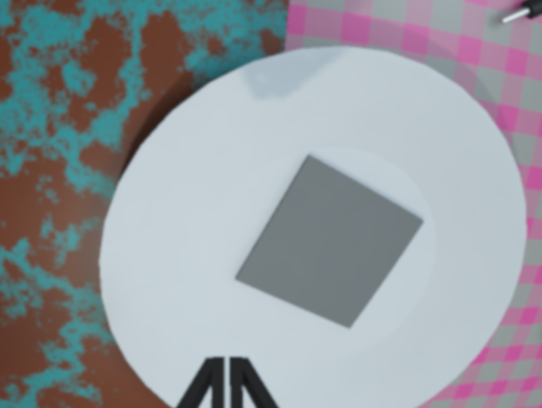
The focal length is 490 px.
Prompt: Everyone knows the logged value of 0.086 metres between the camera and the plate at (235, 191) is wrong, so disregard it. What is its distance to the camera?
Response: 0.221 metres

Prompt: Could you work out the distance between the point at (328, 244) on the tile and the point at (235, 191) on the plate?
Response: 0.052 metres

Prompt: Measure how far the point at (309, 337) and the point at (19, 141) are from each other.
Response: 0.176 metres

